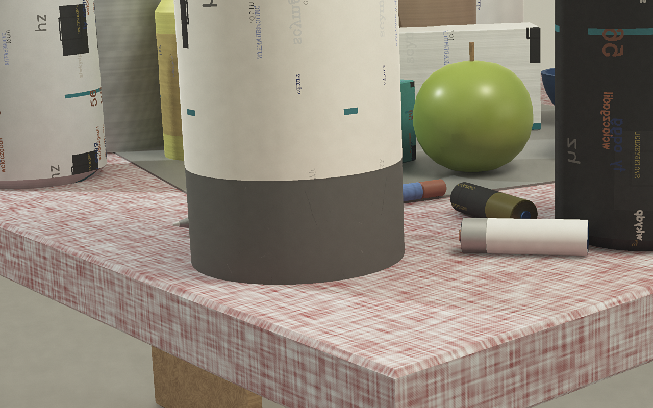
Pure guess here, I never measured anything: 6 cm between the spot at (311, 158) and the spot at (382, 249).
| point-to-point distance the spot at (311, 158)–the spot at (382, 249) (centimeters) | 5 |
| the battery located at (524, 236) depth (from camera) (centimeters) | 47 |
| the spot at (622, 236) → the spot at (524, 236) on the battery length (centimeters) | 4 |
